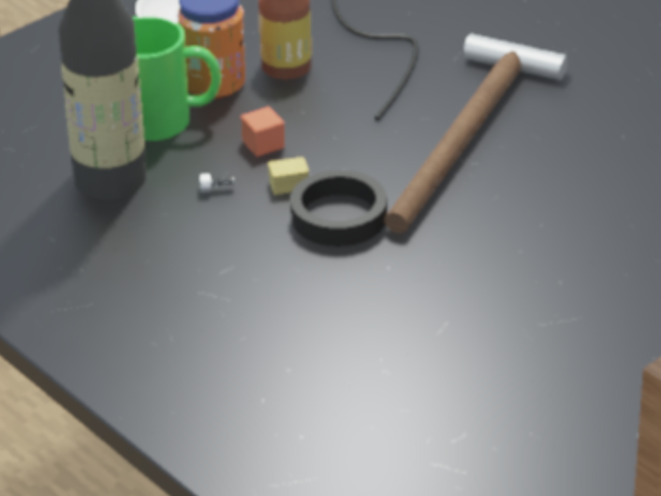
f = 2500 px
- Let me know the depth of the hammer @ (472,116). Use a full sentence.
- The hammer @ (472,116) has a depth from the camera of 2.62 m.
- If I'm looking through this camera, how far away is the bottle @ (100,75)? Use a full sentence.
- The scene depth at the bottle @ (100,75) is 2.46 m.
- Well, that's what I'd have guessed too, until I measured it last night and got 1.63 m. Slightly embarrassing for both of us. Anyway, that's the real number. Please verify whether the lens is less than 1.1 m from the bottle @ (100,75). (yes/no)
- no
